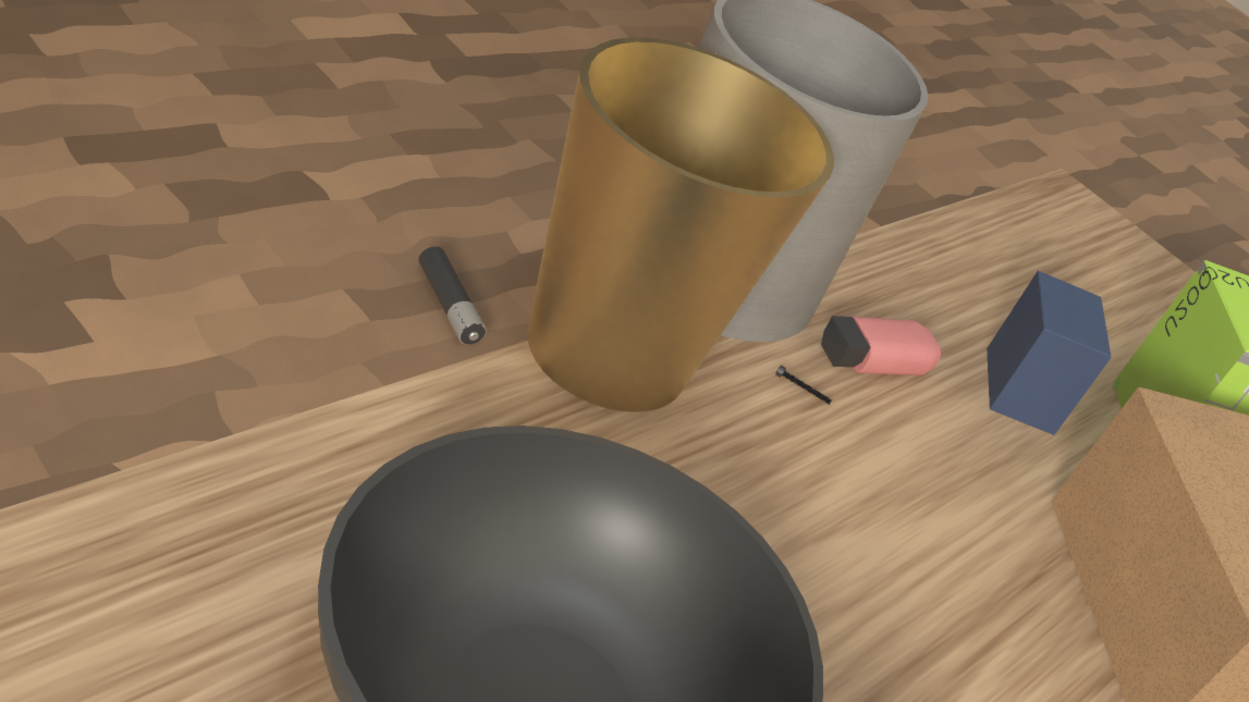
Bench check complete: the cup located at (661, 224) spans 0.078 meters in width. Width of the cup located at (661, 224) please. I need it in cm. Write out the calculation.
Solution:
Actual span = 7.8 cm, as given
There's nothing to calculate: the width is 7.8 cm.
